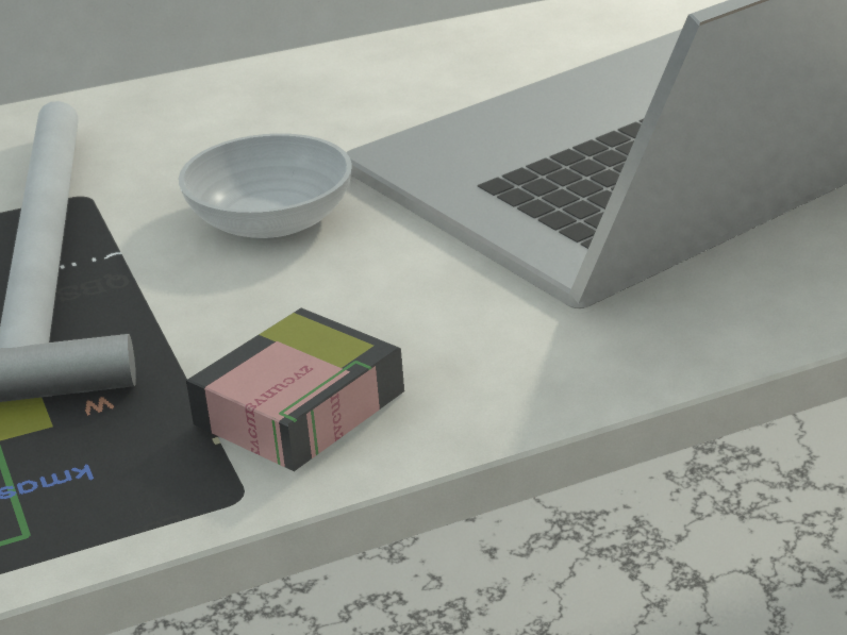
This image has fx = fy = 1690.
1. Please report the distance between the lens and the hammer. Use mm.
890 millimeters.
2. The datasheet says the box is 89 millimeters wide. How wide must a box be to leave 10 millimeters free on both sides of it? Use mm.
109 millimeters.
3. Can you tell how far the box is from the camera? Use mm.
809 millimeters.
